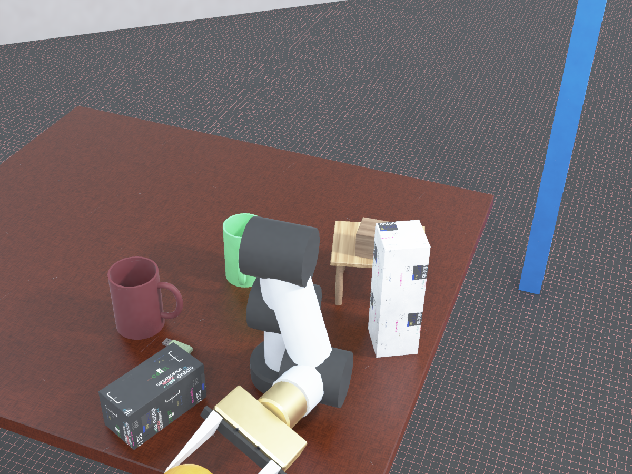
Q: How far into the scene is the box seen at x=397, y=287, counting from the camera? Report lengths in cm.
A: Approximately 120.8 cm.
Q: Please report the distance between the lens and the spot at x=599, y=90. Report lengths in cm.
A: Approximately 367.8 cm.
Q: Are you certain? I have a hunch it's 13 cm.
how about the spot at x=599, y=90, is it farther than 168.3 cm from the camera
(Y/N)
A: Y.
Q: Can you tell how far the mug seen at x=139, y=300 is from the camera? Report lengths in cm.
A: Approximately 126.7 cm.
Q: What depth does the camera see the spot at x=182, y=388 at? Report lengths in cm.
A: Approximately 116.5 cm.
